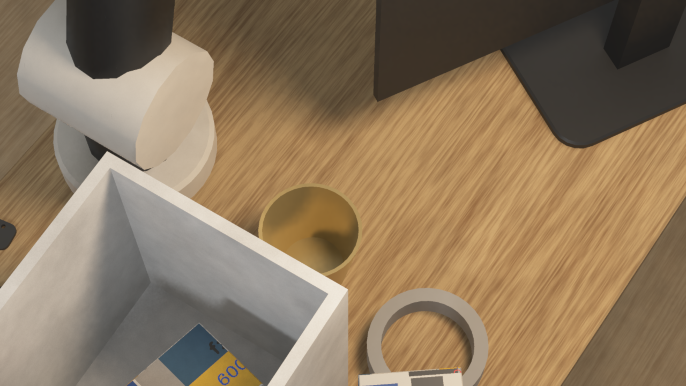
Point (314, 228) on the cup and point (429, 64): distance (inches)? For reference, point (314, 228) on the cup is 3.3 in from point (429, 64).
3.3 in
